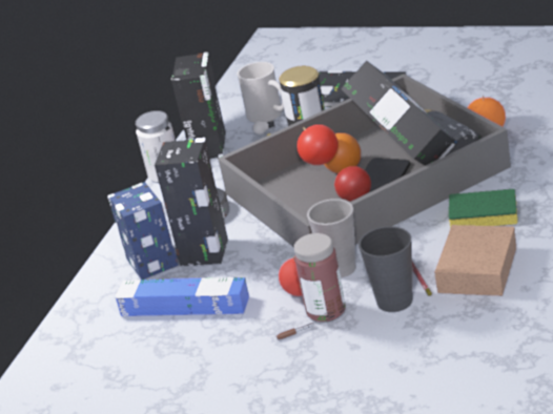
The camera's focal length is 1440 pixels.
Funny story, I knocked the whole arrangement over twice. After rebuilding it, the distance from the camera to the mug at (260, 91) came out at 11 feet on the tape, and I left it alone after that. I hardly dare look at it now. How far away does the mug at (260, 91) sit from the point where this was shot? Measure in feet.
11 feet
